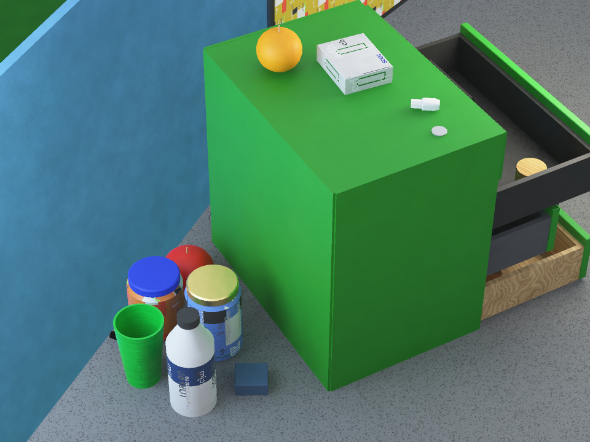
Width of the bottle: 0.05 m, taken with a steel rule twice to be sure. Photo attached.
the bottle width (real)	0.05 m
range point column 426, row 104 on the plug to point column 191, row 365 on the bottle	0.37 m
